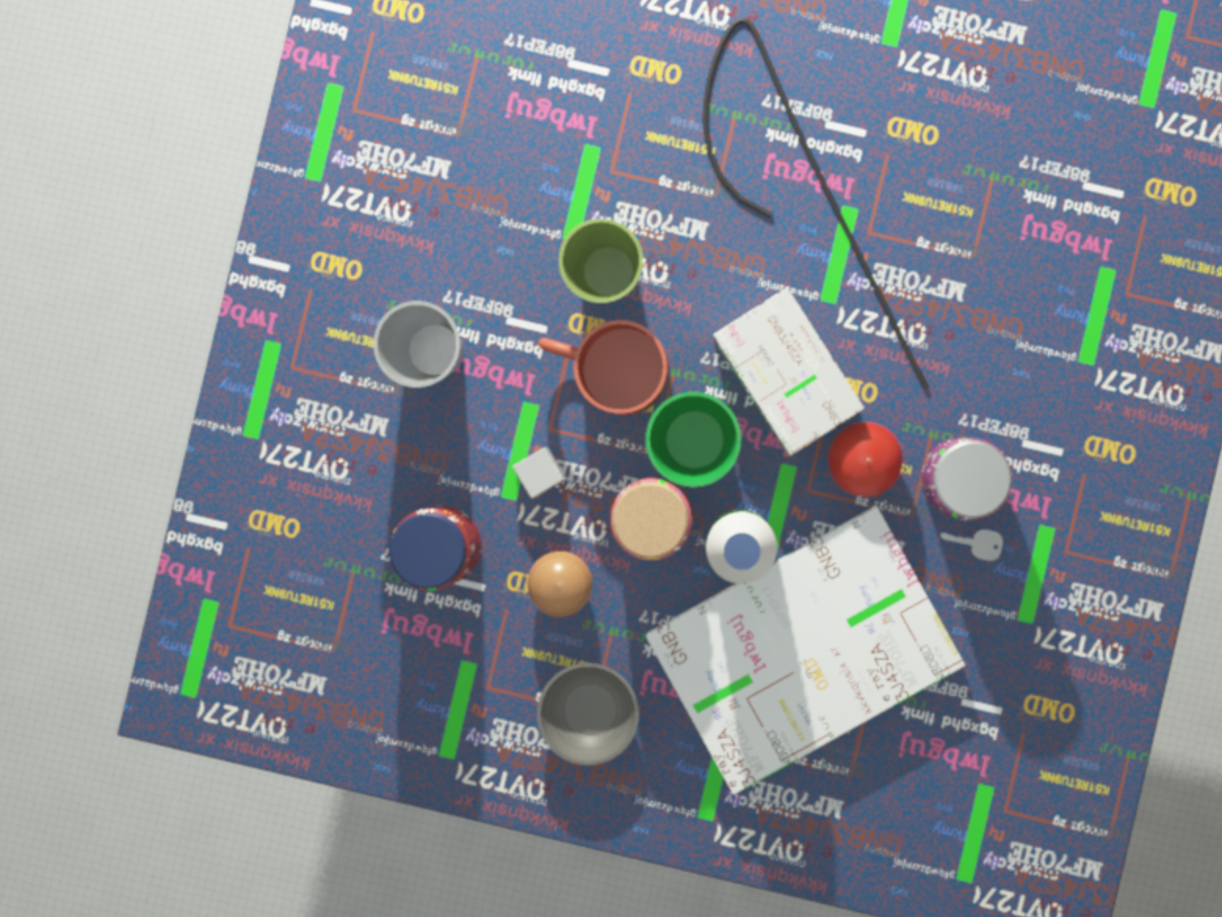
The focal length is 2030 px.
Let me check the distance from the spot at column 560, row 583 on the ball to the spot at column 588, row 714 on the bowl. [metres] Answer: about 0.13 metres
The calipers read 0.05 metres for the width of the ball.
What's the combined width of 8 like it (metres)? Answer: 0.4 metres
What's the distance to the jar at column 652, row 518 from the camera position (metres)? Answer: about 1.58 metres
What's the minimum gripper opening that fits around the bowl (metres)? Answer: about 0.08 metres
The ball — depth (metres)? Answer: about 1.62 metres
